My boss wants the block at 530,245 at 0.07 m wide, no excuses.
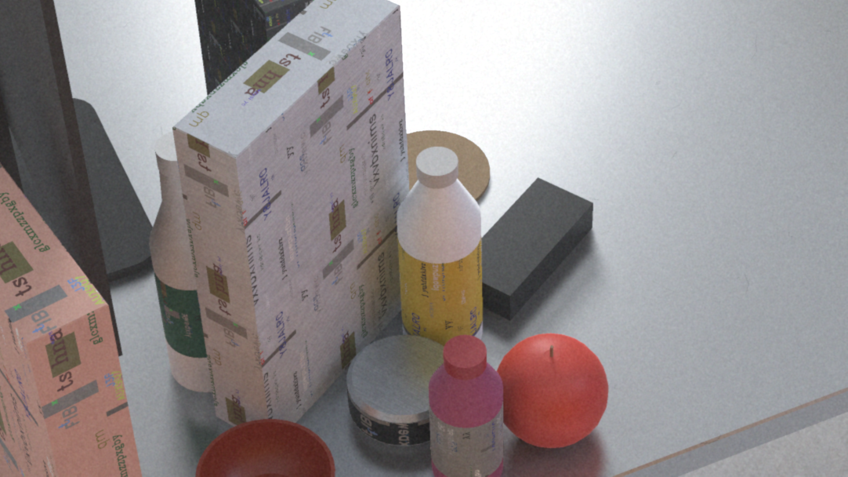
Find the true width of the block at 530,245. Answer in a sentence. My estimate is 0.06 m.
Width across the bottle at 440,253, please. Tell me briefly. 0.06 m
